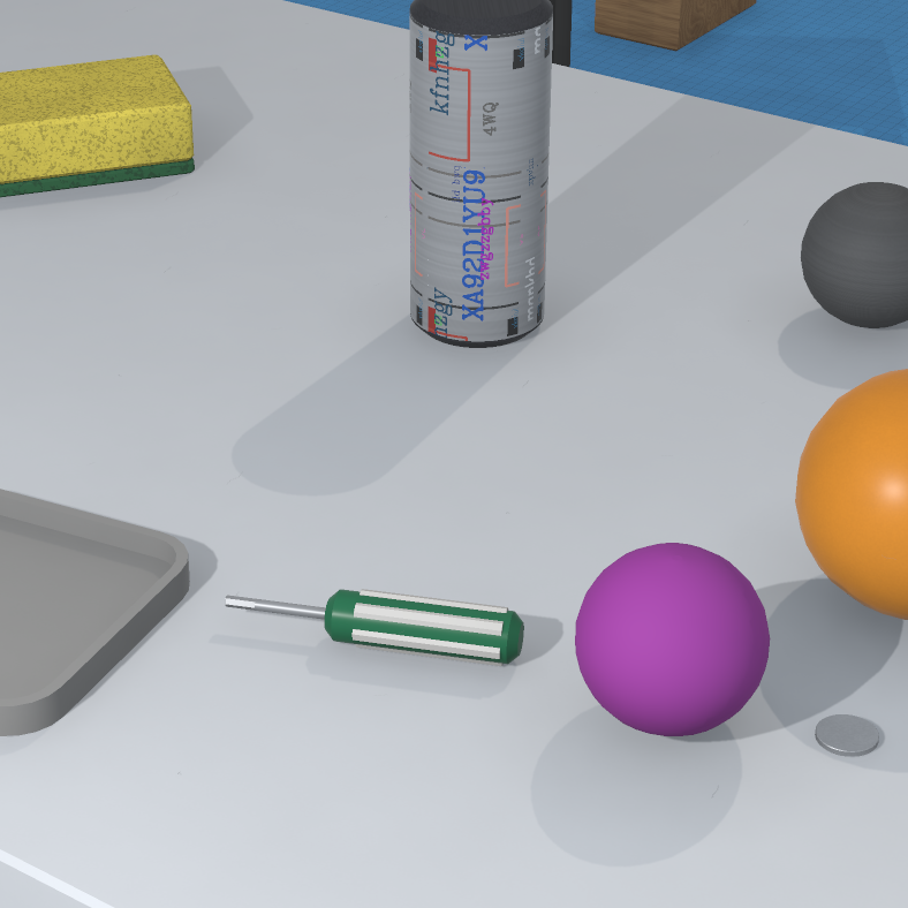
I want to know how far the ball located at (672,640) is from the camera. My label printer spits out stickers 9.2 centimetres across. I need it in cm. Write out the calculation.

True size ≈ 5.5 cm
Edges: (575, 639), (769, 639)
Apparent size = 769 − 575 = 194 px
Focal length ≈ 2340 px
Depth = focal length × true size / apparent size = 2340 × 5.5 / 194 = 66.3 cm
